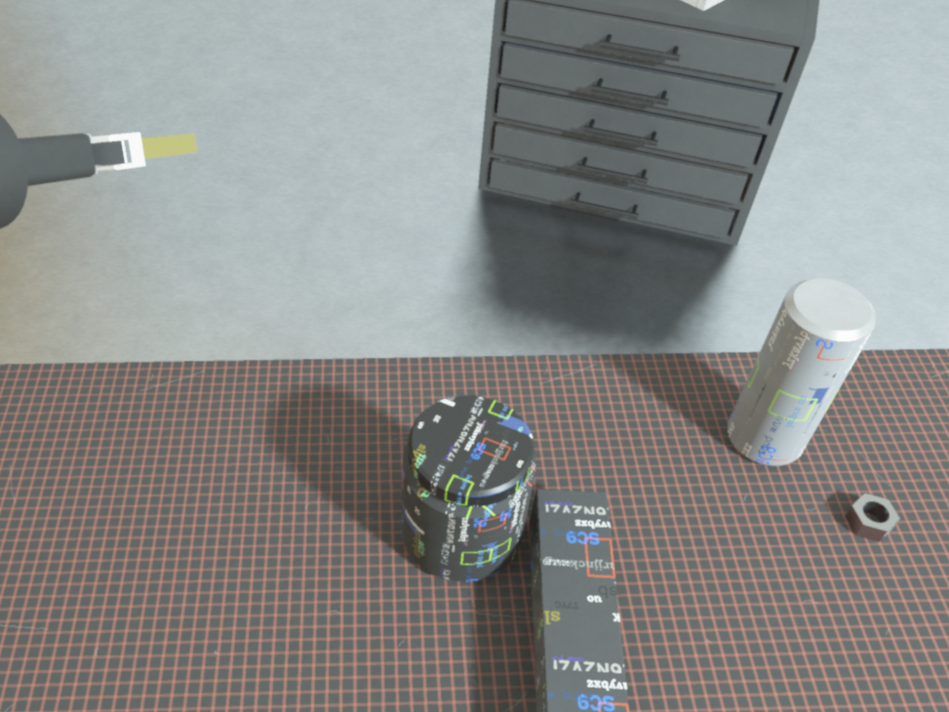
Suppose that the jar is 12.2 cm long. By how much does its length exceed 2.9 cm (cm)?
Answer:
That would be 9.3 cm.
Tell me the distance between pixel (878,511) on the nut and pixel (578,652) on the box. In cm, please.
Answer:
26.2 cm
